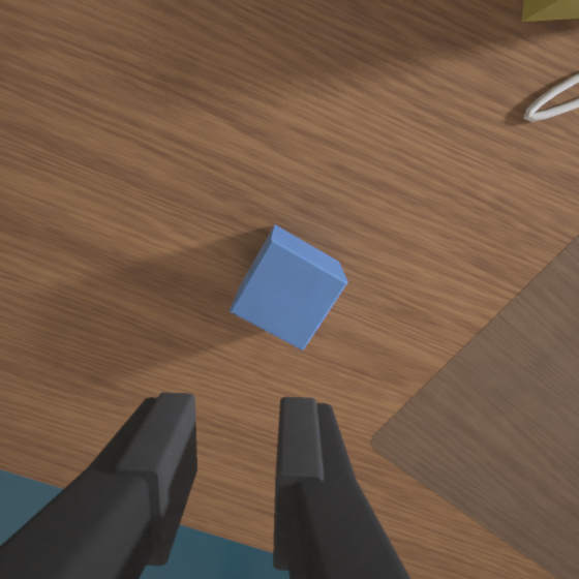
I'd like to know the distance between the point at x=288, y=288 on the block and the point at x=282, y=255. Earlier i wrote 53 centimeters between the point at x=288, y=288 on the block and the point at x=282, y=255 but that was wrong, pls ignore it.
1.6 centimeters

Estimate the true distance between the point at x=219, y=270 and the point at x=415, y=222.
10.9 centimeters

